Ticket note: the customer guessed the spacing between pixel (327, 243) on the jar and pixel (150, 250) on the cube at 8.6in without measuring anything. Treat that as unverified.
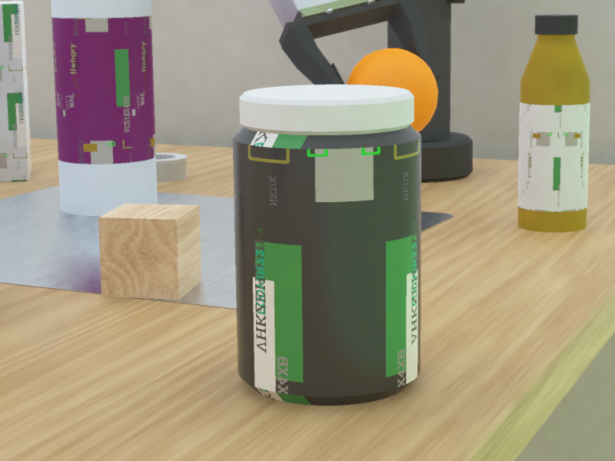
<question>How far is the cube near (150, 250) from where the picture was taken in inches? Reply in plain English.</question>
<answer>The cube near (150, 250) sits 31.9in from the camera.</answer>
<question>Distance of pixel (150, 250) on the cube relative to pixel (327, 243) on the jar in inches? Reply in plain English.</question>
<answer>The distance from pixel (327, 243) on the jar to pixel (150, 250) on the cube is 9.2in.</answer>
